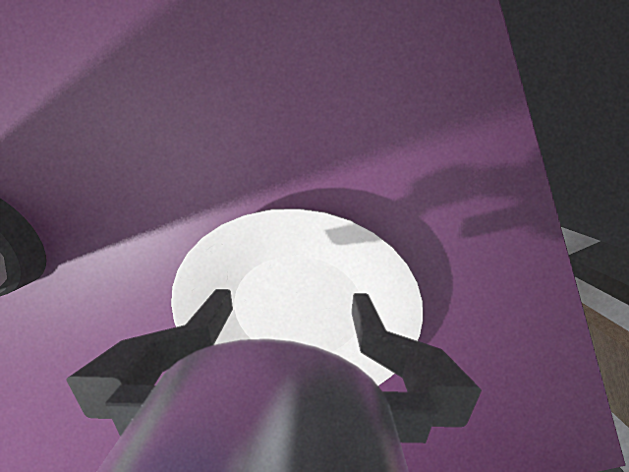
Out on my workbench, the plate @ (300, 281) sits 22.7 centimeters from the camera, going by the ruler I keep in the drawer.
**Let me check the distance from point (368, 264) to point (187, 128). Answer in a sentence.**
It comes to 19.3 centimeters.

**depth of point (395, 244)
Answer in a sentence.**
The depth is 21.2 centimeters.

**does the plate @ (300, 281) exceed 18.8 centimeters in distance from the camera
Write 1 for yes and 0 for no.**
1

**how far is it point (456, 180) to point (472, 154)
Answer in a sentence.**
It comes to 2.2 centimeters.

